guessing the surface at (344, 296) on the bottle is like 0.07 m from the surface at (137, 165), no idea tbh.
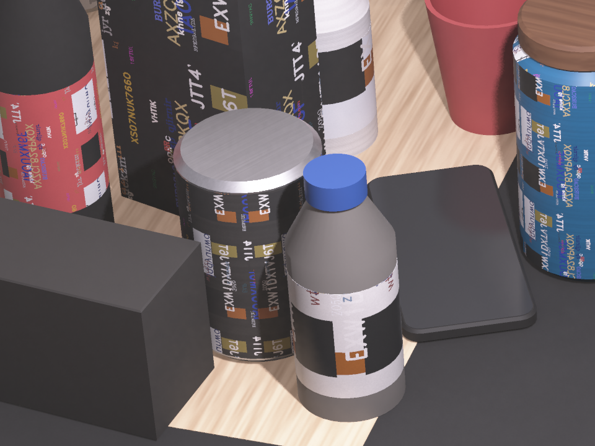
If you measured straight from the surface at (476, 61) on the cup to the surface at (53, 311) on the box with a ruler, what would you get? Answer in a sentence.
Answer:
They're about 0.31 m apart.
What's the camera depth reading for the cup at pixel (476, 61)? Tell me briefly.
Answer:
Somewhere near 1.72 m.
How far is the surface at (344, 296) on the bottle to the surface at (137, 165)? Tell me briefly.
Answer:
About 0.24 m.
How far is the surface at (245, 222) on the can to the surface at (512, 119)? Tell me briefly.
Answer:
Roughly 0.26 m.
